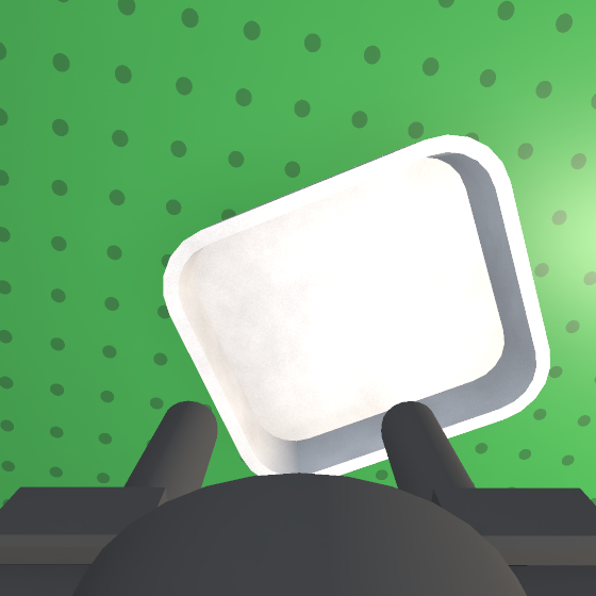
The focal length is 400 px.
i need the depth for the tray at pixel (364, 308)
about 0.209 m
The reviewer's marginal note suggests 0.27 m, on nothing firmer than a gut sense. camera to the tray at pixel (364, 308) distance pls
about 0.209 m
